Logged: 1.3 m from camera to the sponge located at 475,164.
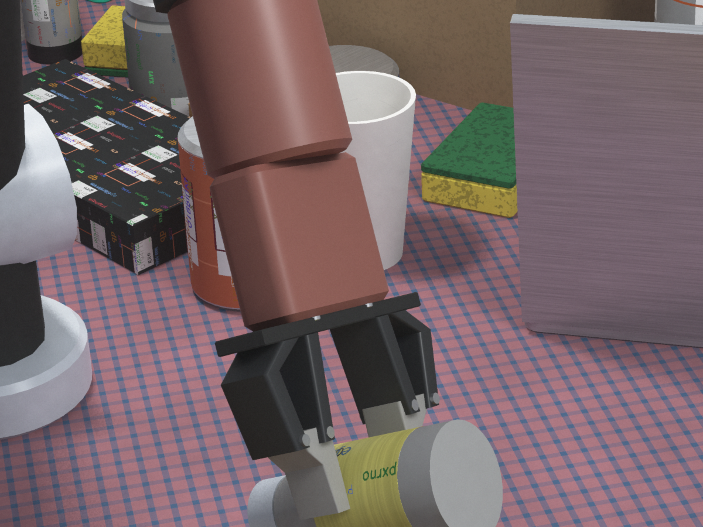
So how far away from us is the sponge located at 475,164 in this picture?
1.3 m.
